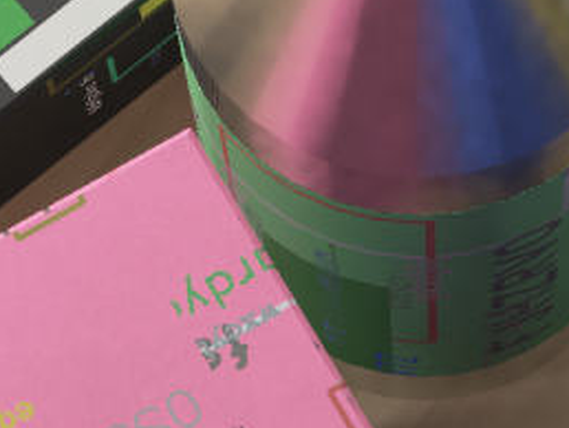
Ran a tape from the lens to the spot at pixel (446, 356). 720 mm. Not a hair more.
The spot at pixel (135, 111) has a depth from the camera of 770 mm.
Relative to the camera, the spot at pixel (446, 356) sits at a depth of 720 mm.
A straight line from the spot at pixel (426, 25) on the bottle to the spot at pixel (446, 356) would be 136 mm long.
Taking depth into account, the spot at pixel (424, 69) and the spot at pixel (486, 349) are 130 mm apart.
